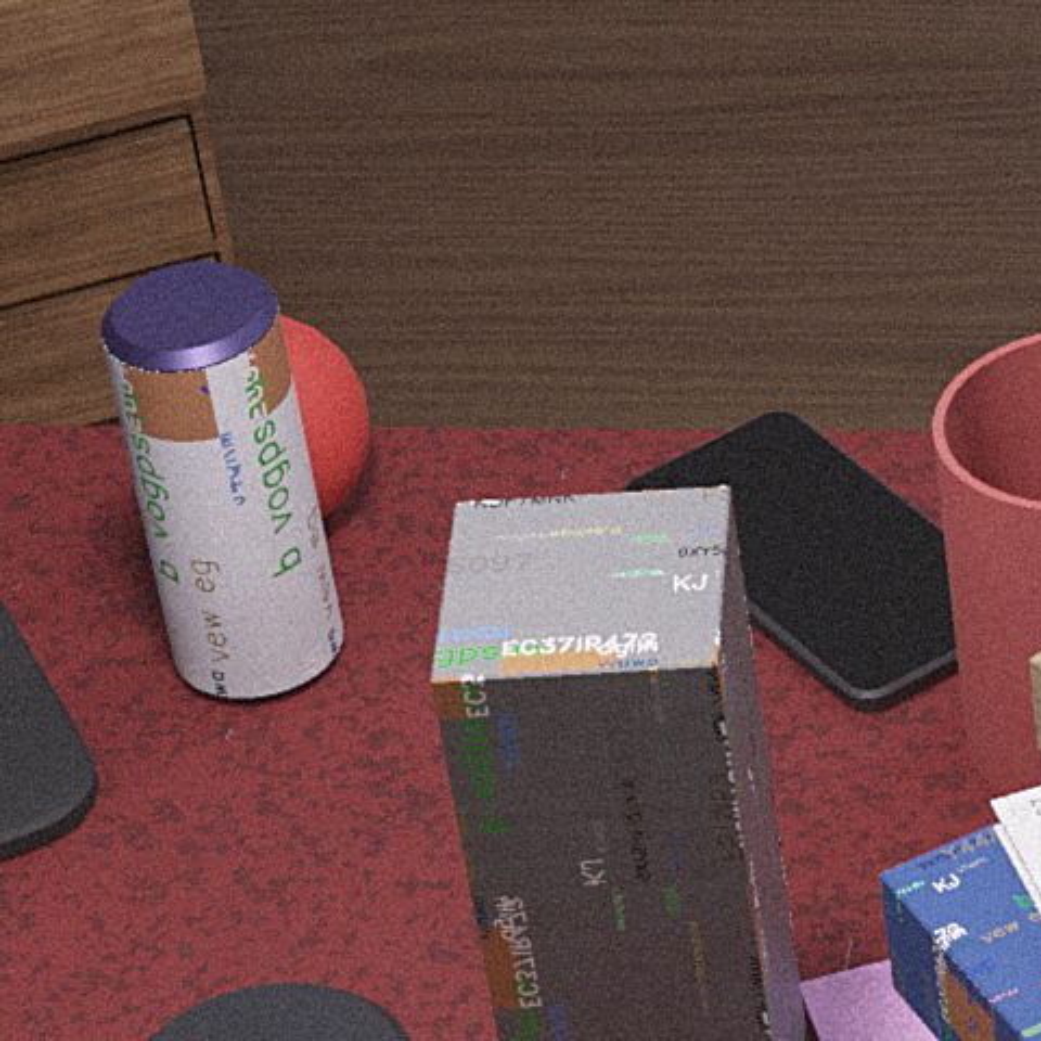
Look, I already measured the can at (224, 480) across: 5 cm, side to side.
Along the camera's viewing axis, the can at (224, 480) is 151 cm out.
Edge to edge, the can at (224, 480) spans 5 cm.
